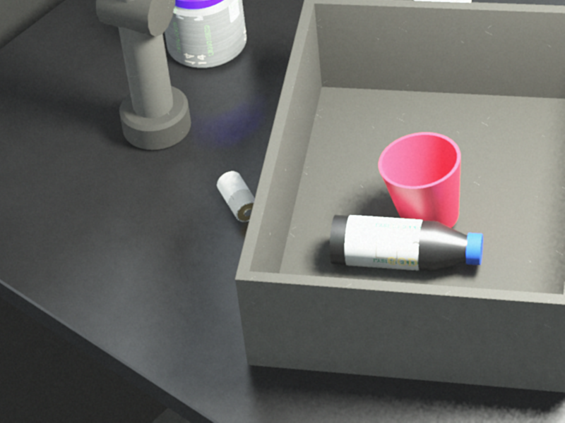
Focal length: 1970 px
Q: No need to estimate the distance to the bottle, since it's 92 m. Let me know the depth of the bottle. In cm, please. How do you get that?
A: 92 m can't be right, so I'll go by the picture.
True size ≈ 4.7 cm
Edges: (404, 268), (407, 219)
Apparent size = √((407 − 404)² + (268 − 219)²) = 49 px
Distance = focal length × true size ÷ apparent size = 1970 × 4.7 ÷ 49 = 189.0 cm
